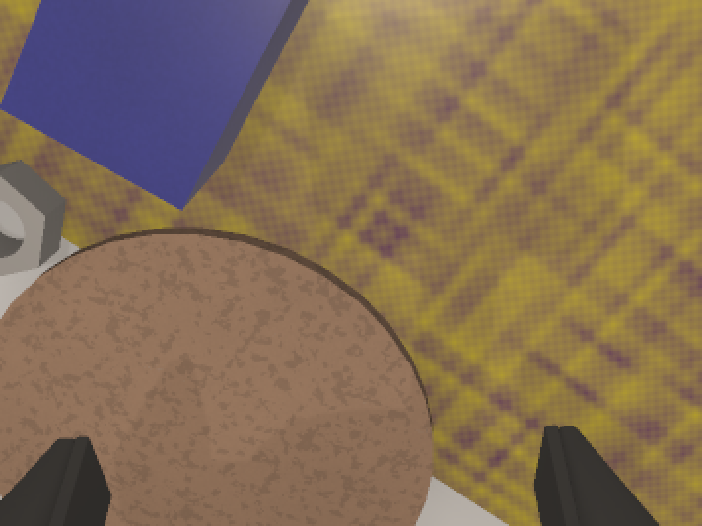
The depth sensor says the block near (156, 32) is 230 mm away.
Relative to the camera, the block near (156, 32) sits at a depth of 230 mm.
